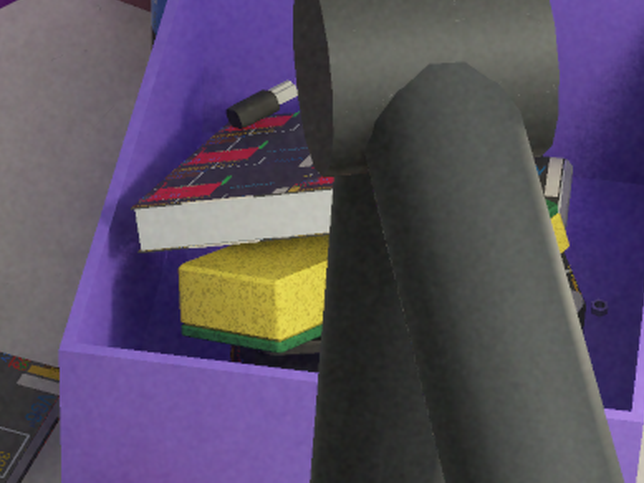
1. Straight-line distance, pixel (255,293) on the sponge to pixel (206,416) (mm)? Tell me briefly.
Roughly 70 millimetres.
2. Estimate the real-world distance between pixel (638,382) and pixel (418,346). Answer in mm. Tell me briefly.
About 677 millimetres.
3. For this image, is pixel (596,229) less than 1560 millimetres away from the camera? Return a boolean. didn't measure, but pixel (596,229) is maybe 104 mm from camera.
False
